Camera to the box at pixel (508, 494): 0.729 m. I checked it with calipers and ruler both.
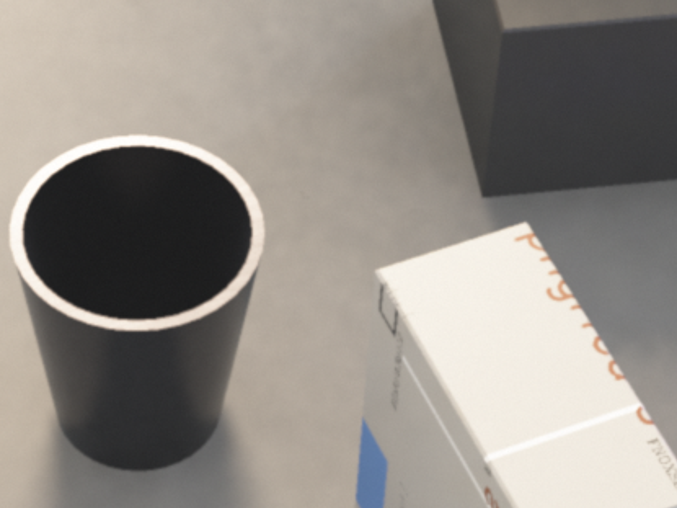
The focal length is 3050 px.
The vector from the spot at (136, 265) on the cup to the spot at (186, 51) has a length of 0.132 m.
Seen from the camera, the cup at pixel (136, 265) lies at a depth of 0.95 m.
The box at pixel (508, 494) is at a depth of 0.729 m.
